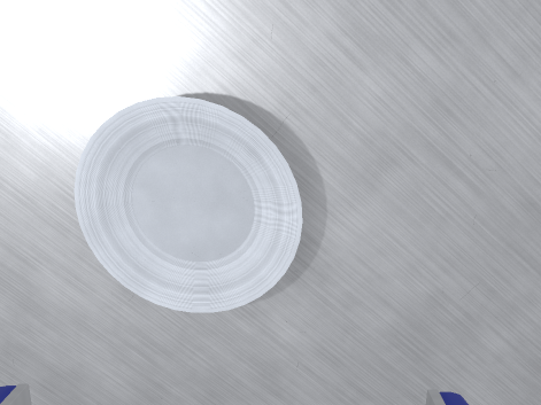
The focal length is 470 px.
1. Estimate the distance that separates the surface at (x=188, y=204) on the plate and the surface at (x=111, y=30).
Around 124 millimetres
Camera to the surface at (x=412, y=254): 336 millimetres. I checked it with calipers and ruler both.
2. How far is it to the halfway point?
168 millimetres
